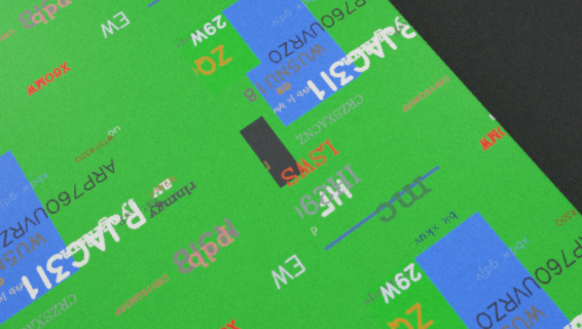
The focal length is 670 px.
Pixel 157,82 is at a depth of 0.211 m.
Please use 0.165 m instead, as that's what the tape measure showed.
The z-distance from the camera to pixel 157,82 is 0.165 m.
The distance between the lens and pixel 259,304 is 0.143 m.
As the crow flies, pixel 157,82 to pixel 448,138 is 0.071 m.
